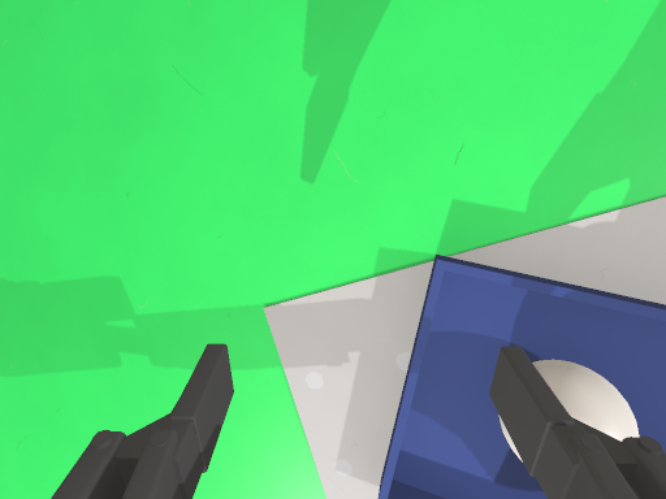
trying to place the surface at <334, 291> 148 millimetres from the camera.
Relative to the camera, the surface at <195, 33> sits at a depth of 184 millimetres.
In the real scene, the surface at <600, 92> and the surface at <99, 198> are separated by 259 millimetres, point to point.
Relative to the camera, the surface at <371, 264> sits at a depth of 176 millimetres.
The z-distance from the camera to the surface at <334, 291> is 181 millimetres.
